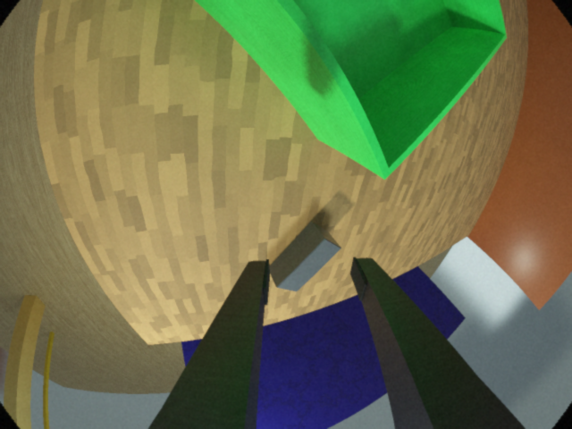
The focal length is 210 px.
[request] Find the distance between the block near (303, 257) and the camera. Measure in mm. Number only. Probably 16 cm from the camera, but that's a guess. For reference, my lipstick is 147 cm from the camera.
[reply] 215
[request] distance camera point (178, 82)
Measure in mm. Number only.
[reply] 110
